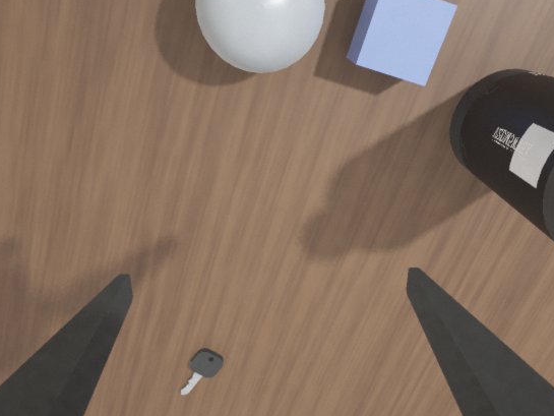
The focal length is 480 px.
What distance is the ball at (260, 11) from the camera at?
188 millimeters
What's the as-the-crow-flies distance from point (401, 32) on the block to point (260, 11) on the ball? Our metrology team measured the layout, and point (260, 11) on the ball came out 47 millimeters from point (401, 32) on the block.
47 millimeters
